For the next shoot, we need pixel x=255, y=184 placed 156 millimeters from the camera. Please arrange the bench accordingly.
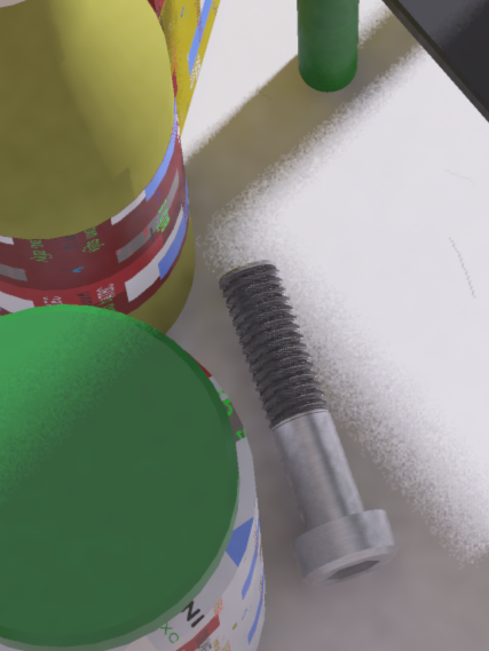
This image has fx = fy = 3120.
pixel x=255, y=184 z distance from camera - 804 millimeters
